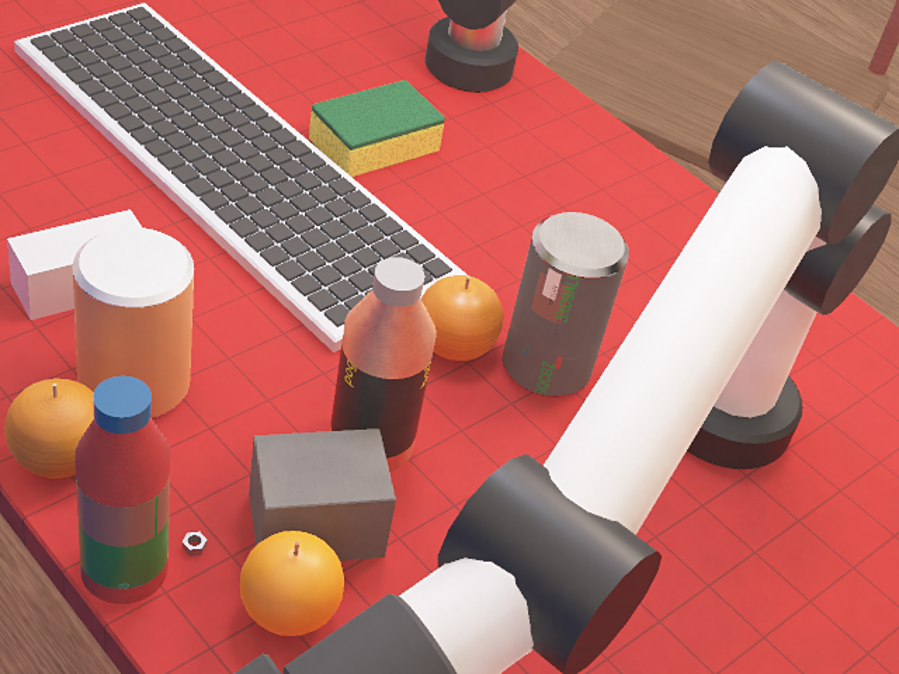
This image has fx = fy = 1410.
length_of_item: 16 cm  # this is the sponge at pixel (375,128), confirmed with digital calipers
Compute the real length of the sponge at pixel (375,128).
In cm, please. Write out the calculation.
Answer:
Physical span = 16.0 cm, as given
There's nothing to calculate: the length is 16.0 cm.
